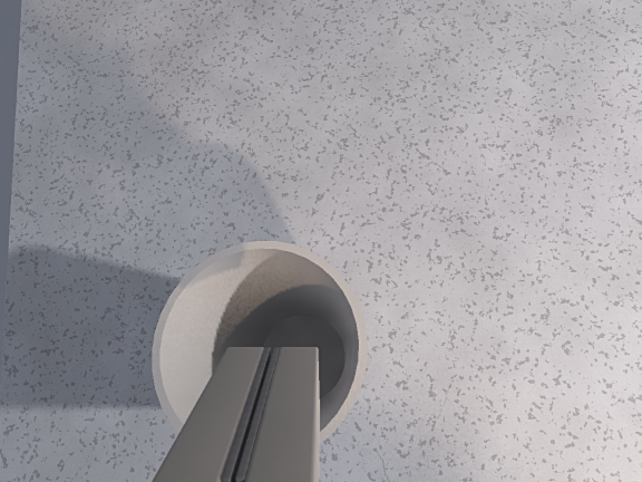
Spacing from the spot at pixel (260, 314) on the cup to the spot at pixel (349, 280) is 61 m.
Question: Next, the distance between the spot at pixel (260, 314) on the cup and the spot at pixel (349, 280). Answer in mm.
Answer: I think there's been a mix-up: it looks like 61 millimeters, not 61 m.

